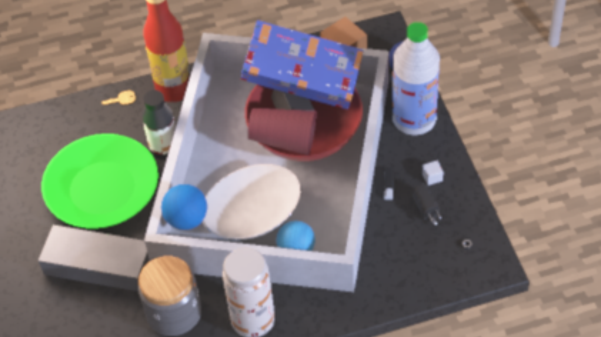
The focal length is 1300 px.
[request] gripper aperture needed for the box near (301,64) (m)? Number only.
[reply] 0.09
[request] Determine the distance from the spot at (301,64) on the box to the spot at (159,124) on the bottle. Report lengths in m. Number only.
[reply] 0.24
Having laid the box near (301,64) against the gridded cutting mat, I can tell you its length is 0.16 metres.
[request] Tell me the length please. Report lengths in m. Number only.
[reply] 0.16
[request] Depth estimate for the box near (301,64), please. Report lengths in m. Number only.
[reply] 1.86
